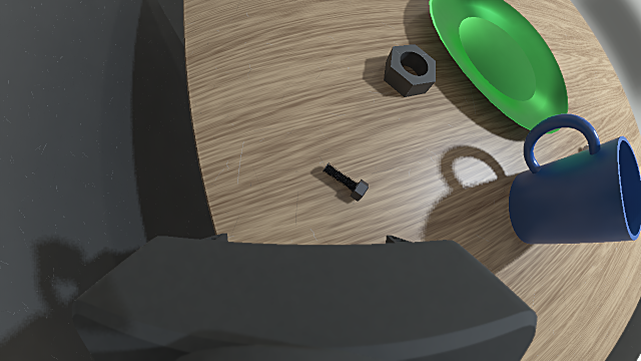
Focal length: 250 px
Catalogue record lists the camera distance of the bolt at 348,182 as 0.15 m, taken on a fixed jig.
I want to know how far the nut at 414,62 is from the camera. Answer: About 0.17 m.
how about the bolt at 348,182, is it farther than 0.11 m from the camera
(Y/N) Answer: Y.
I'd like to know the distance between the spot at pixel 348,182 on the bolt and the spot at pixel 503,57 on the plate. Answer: About 0.22 m.
